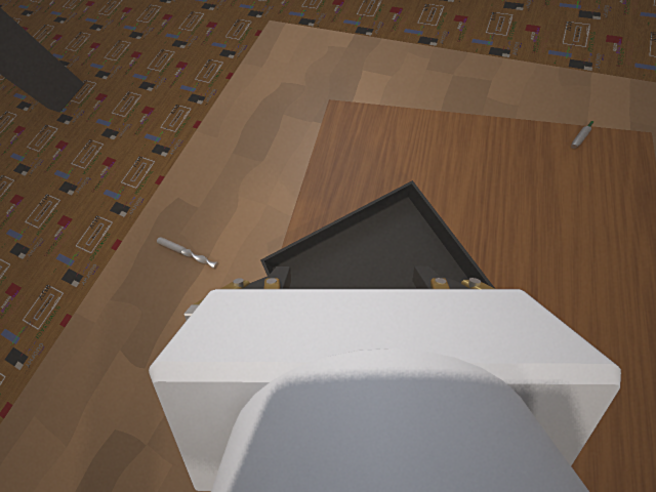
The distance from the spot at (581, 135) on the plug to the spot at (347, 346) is 16.2 inches.
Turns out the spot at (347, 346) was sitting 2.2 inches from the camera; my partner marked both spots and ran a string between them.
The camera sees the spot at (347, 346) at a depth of 2.2 inches.
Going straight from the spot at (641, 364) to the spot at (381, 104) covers 15.3 inches.
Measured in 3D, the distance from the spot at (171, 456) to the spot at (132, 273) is 8 inches.
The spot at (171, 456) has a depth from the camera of 9.6 inches.
